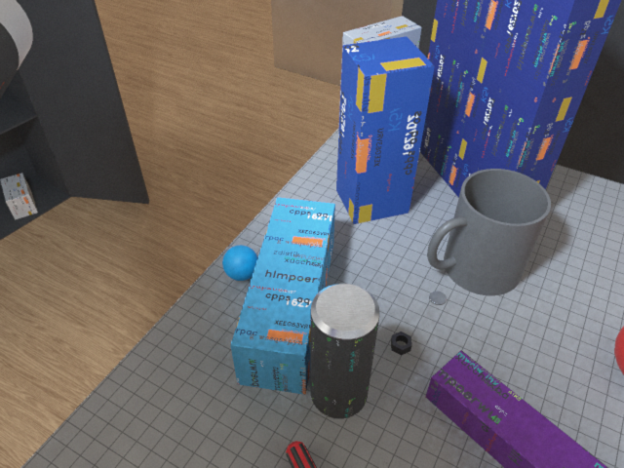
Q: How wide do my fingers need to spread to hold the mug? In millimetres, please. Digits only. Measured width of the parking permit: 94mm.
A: 85
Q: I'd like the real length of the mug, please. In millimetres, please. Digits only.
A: 135
